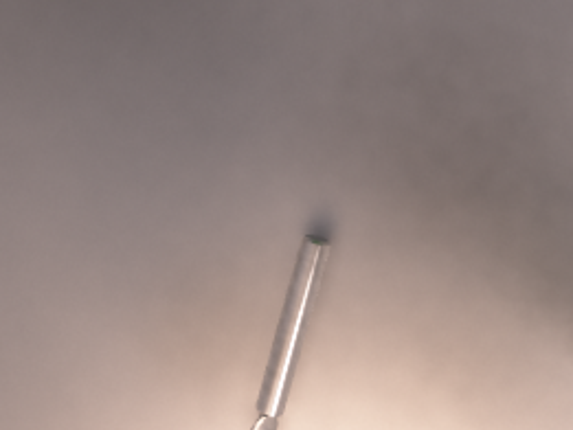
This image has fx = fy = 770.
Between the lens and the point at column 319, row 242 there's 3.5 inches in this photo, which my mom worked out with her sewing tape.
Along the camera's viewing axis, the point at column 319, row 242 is 3.5 inches out.
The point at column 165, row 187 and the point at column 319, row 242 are 0.8 inches apart.
